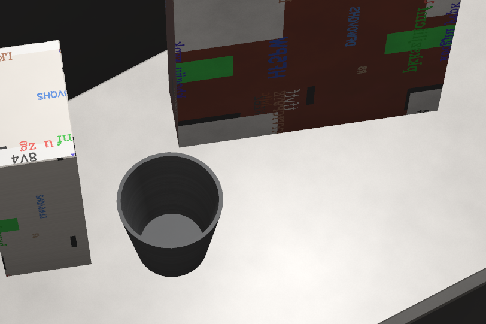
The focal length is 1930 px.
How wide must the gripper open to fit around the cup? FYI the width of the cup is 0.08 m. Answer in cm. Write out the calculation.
Real size = 8.0 cm, as given
There's nothing to calculate: the width is 8.0 cm.
